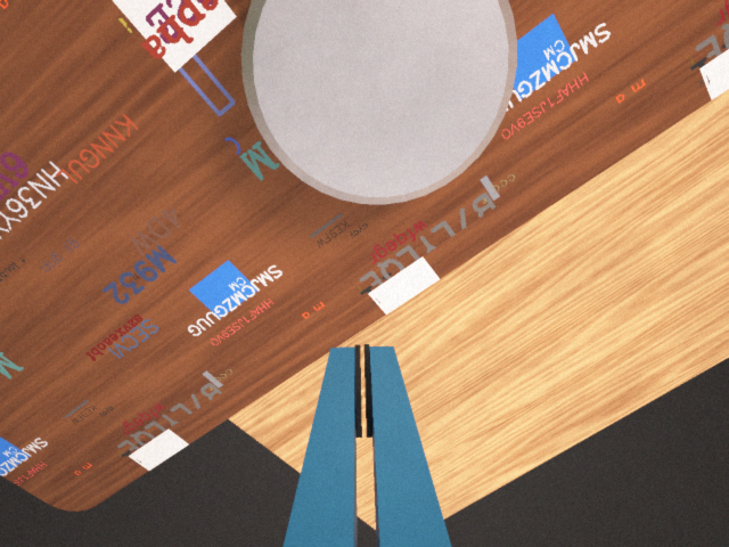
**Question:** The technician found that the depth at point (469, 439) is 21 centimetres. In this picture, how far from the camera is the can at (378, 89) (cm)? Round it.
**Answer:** 12 centimetres

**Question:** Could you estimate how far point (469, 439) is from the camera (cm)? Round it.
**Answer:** 21 centimetres

